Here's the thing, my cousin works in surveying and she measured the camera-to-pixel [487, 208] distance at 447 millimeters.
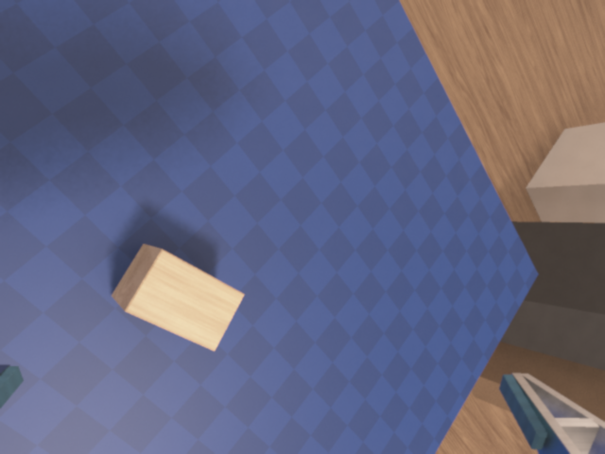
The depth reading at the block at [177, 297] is 224 millimeters.
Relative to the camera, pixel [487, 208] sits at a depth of 447 millimeters.
